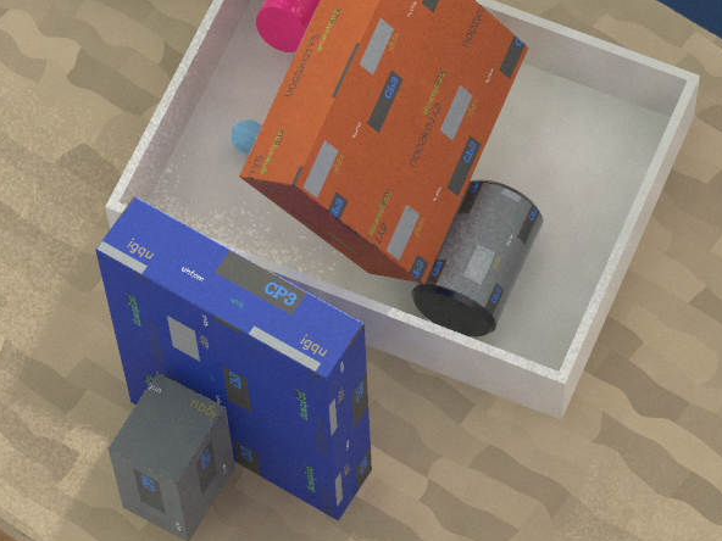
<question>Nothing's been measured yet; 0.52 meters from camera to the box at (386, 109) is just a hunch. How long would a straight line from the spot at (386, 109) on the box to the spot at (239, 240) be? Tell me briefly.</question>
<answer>Straight line: 0.22 meters.</answer>
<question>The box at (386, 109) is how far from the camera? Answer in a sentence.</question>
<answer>Its depth is about 2.41 meters.</answer>
